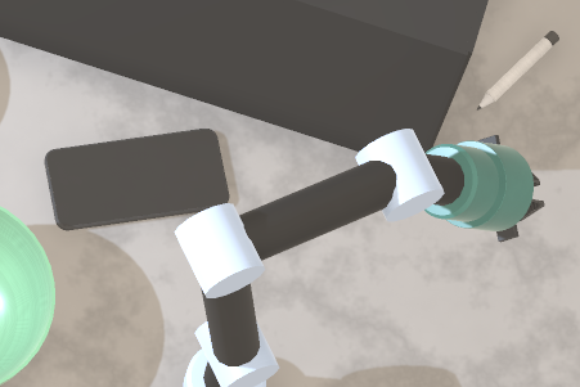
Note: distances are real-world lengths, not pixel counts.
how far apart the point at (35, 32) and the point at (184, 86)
0.14 m
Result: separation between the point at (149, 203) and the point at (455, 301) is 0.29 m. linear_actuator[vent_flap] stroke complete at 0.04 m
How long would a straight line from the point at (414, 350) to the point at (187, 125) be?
0.29 m
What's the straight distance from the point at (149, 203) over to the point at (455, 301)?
0.29 m
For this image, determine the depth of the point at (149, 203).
5.14 m
